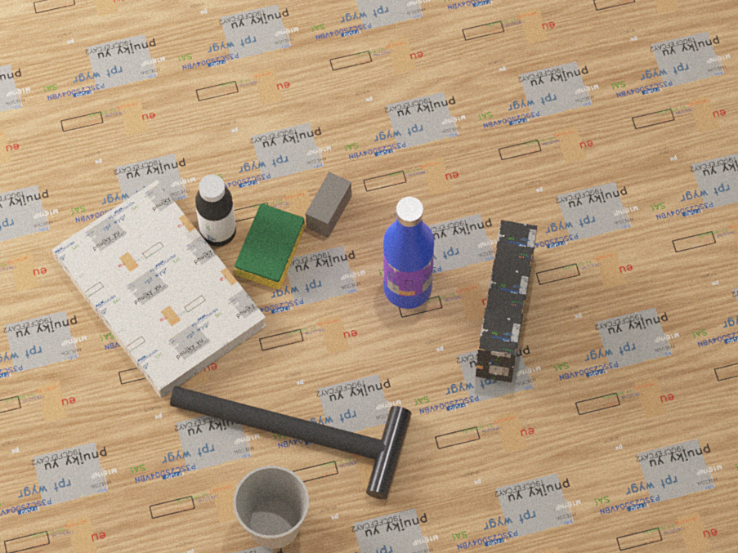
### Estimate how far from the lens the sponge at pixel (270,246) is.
10.2 ft

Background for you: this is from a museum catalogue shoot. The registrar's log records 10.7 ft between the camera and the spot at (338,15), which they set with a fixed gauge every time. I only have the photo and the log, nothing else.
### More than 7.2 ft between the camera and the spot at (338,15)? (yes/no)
yes

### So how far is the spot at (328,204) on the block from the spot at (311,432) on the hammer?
1 ft

